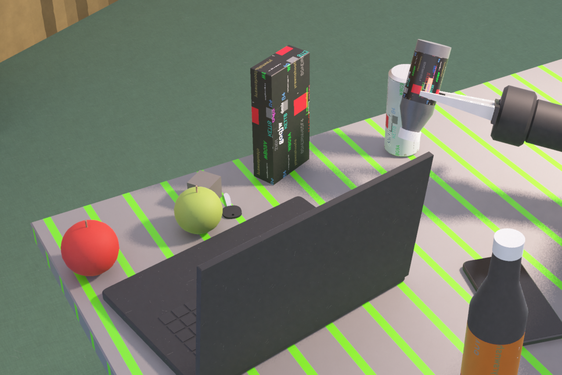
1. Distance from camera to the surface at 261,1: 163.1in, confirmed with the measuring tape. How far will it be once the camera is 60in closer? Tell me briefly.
It works out to 103.1in.
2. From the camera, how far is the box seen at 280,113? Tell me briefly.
55.2in from the camera.
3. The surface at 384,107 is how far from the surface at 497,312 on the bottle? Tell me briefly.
Straight line: 97.4in.
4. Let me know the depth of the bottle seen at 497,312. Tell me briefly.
That's 39.8in.
